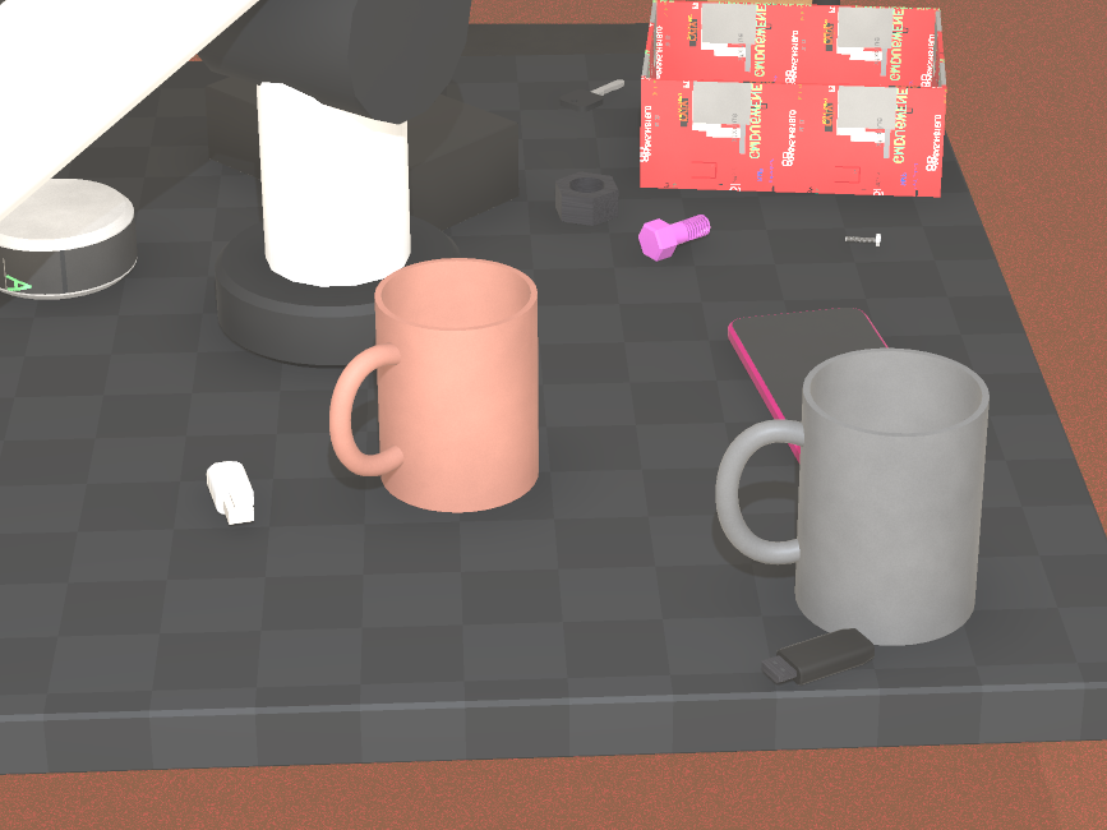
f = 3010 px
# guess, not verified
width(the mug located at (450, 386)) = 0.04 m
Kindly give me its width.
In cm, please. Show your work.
Depth: about 136.8 cm
Opposite edges: (336, 384), (538, 384)
Apparent size = 538 - 336 = 202 px
Real size = depth * apparent size / focal length = 136.8 * 202 / 3010 = 9.2 cm
